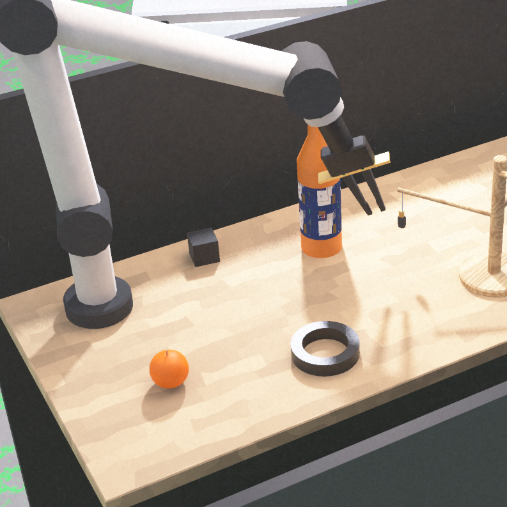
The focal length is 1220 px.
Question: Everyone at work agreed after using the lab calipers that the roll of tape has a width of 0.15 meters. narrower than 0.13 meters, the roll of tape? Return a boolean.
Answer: false

